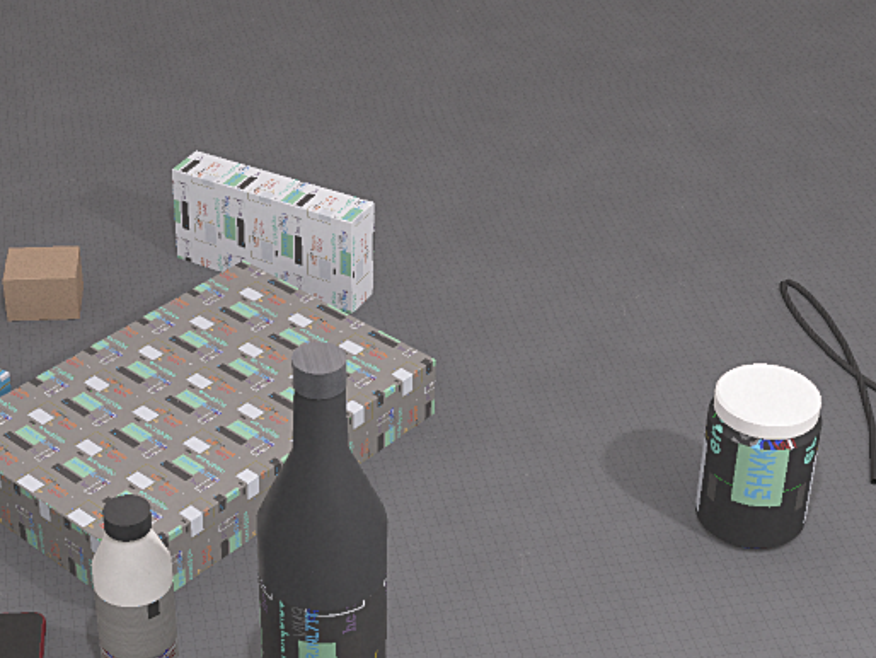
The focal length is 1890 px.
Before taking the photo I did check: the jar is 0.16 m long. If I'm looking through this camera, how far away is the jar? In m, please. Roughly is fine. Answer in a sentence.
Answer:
The jar is at a depth of 1.59 m.
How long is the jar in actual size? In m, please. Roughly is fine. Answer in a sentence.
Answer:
The overall length of the jar works out to 0.16 m.
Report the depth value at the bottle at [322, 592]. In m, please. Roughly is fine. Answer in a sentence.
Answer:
The camera is separated from the bottle at [322, 592] by 1.33 m.
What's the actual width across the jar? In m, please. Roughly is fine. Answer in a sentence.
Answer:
For the jar, the width is 0.09 m.
